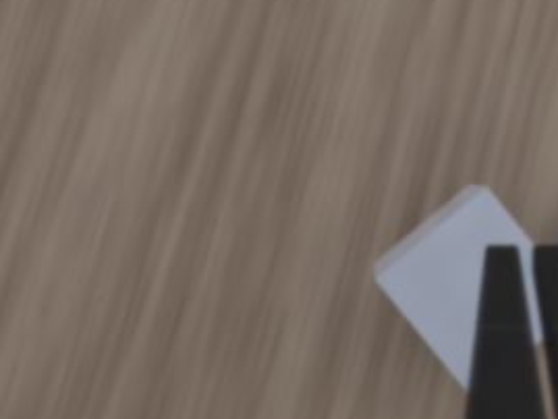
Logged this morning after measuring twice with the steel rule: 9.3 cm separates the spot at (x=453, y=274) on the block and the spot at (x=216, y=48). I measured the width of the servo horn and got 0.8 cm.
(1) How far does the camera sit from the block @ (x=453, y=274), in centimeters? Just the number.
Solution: 17.5
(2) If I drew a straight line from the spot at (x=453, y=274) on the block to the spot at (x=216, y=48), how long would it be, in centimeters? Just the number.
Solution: 9.3
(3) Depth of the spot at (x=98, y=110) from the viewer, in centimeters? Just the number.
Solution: 21.6
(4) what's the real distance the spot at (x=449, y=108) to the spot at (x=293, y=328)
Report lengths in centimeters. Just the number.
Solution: 7.6
